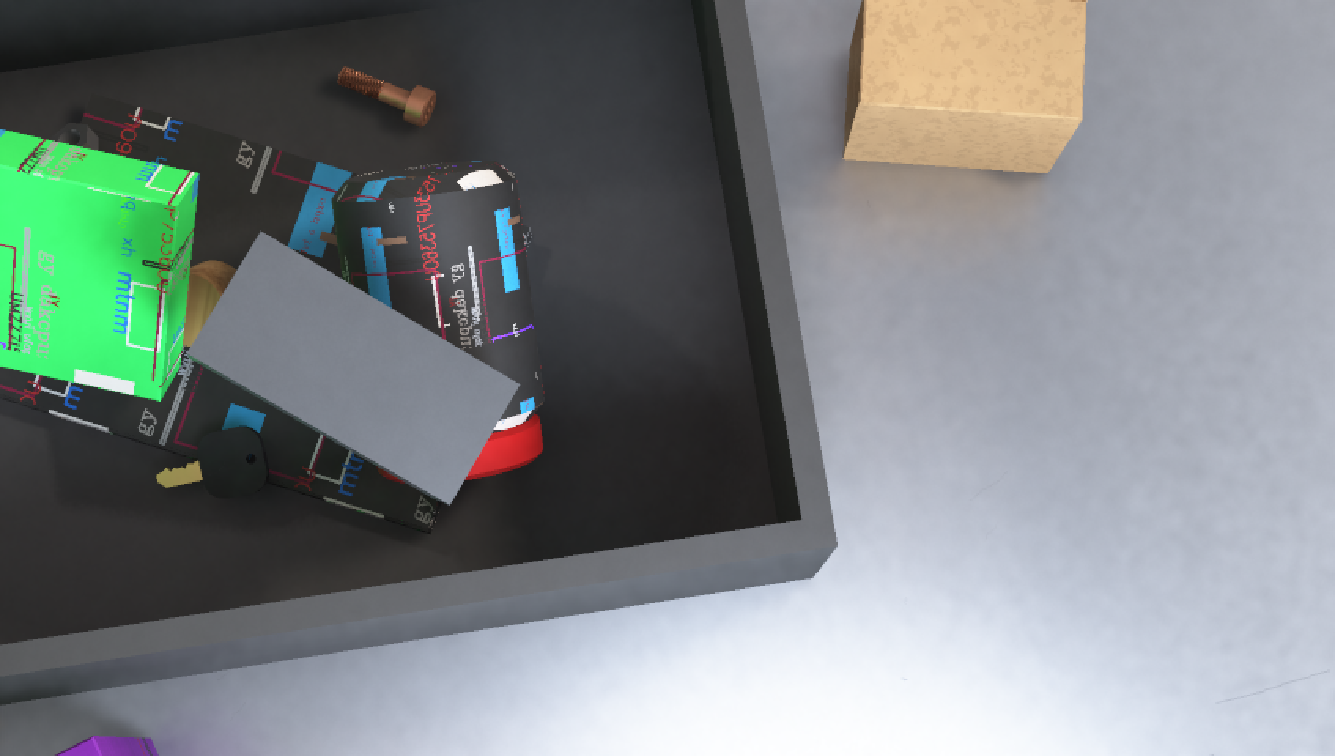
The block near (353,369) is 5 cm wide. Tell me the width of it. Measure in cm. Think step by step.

Actual size: about 5.0 cm (given)
There's nothing to calculate: the width is 5.0 cm.
